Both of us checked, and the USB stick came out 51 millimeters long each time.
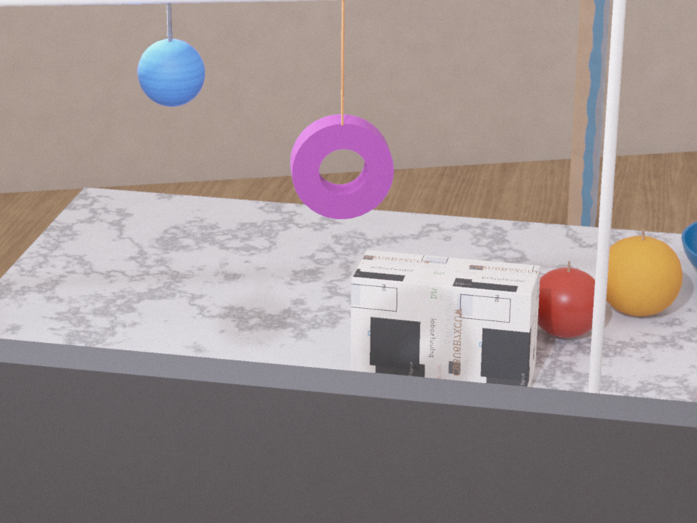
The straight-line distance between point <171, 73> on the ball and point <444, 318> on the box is 515 millimeters.
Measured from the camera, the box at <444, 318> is 1615 millimeters away.
